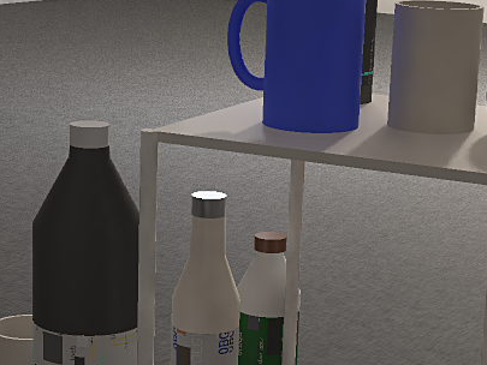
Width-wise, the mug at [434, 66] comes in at 6.4 centimeters.
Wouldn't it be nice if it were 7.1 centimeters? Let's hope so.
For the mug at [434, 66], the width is 6.4 centimeters.
